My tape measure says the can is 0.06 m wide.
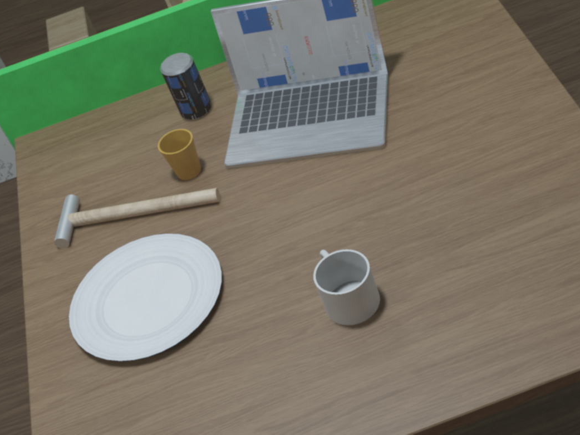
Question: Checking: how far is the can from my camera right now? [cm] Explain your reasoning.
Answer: Actual size = 6.0 cm (from the question)
Edge pixels: (171, 93), (201, 79)
Size in pixels = sqrt((201 - 171)^2 + (93 - 79)^2) = 33 px
Focal length: about 1020 px
Distance = focal length * actual size / size in pixels = 1020 * 6.0 / 33 = 185.5 cm
